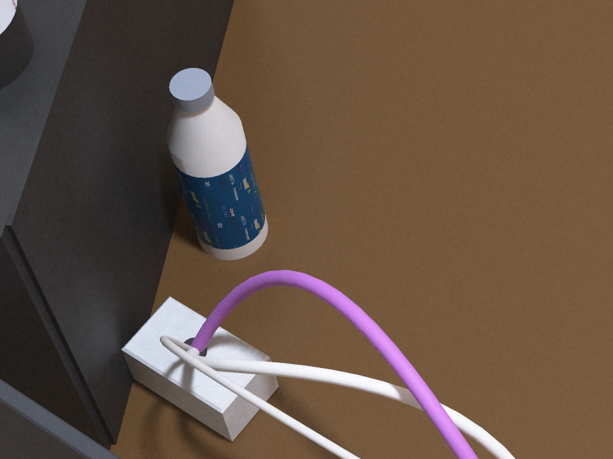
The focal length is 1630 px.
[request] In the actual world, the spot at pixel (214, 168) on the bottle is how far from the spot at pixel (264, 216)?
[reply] 103mm
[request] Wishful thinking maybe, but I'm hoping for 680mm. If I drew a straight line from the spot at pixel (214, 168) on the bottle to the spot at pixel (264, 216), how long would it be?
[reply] Roughly 103mm.
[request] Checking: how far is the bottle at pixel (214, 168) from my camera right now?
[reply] About 1177mm.
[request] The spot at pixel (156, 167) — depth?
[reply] Roughly 1242mm from the viewpoint.
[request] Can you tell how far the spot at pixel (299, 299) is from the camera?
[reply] The camera is 1241mm from the spot at pixel (299, 299).
